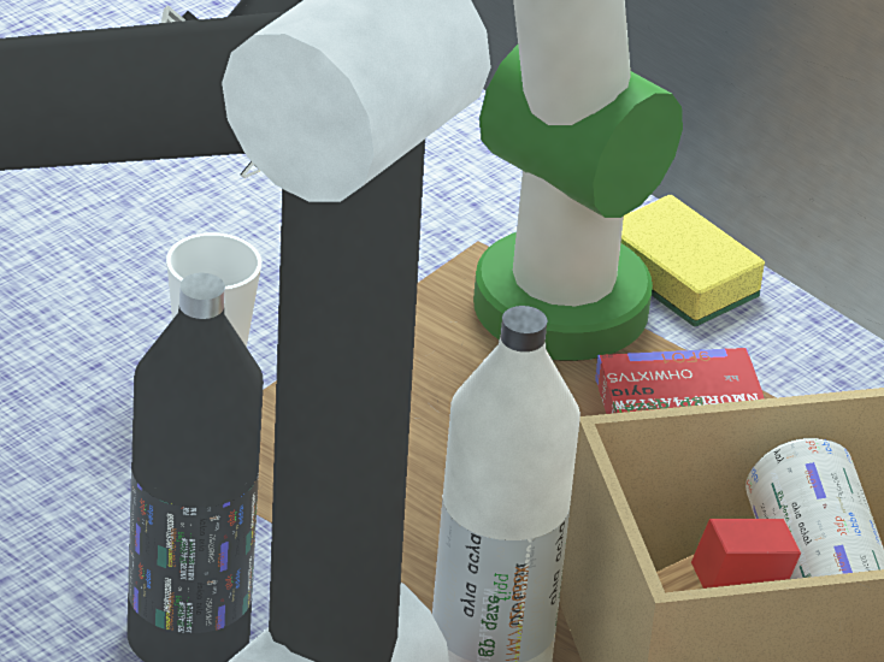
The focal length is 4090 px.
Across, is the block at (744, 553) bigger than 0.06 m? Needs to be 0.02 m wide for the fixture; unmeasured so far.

no

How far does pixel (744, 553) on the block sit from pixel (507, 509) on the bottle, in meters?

0.17

